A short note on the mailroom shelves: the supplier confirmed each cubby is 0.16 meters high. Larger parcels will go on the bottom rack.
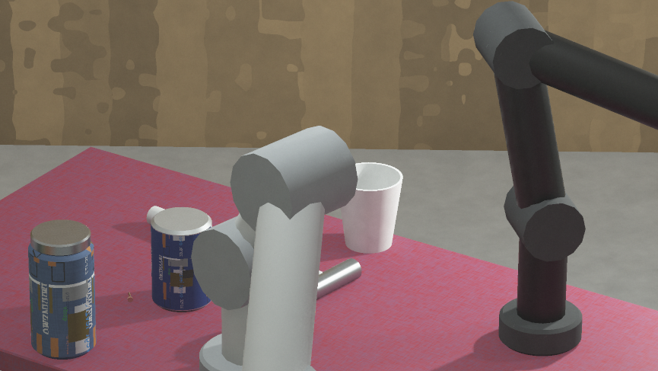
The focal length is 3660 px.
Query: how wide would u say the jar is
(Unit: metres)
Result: 0.08 meters.
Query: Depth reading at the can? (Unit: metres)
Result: 4.41 meters.
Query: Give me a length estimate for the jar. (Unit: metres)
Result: 0.16 meters.
